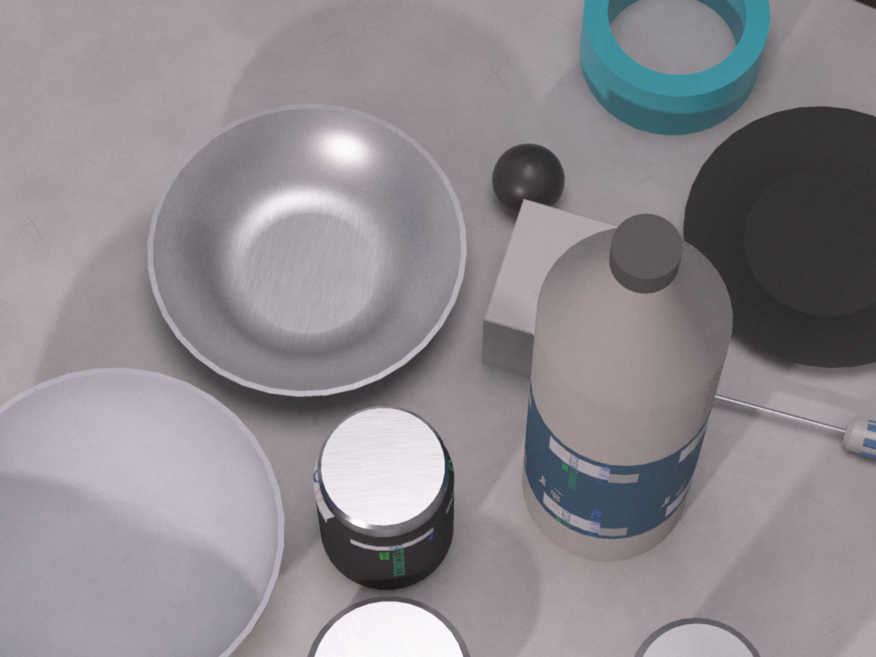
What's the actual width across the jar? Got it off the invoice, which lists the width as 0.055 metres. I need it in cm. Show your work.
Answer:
Actual size = 5.5 cm (as stated)
So the width is 5.5 cm.
